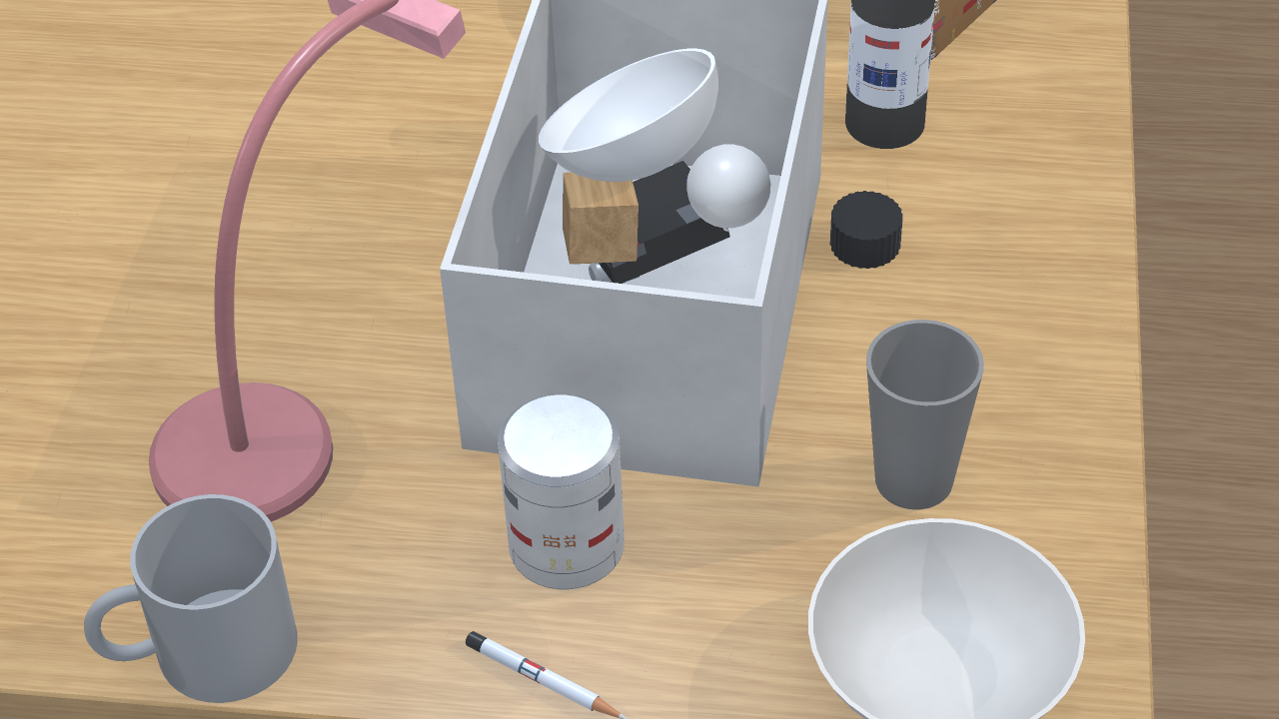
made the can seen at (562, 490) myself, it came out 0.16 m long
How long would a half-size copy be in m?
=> 0.08 m
